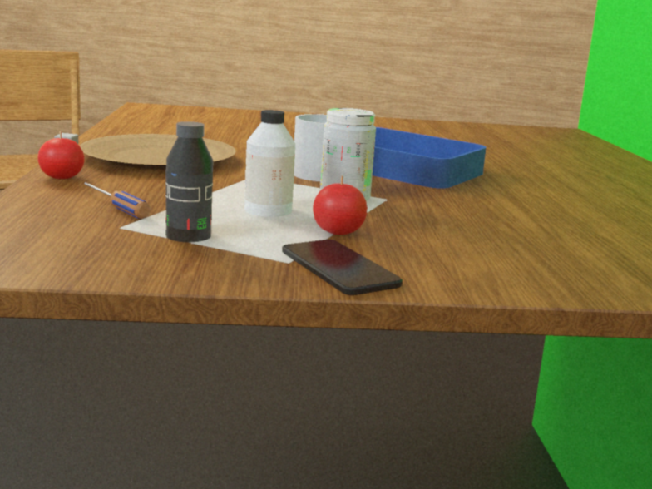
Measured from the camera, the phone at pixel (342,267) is 78.9 centimeters away.
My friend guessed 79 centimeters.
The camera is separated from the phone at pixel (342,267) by 78.9 centimeters.
